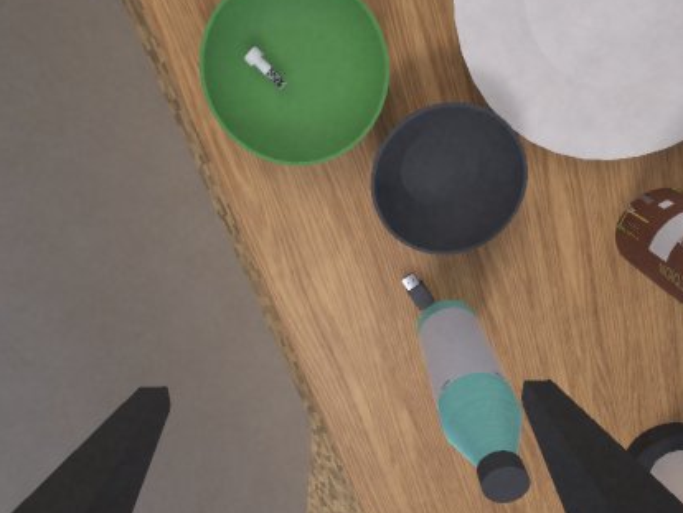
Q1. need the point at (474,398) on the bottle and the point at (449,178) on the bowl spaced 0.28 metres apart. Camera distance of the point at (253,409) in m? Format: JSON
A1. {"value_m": 1.266}

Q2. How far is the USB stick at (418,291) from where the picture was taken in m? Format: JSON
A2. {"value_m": 0.46}

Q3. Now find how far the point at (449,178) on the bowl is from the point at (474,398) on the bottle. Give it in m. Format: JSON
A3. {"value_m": 0.176}

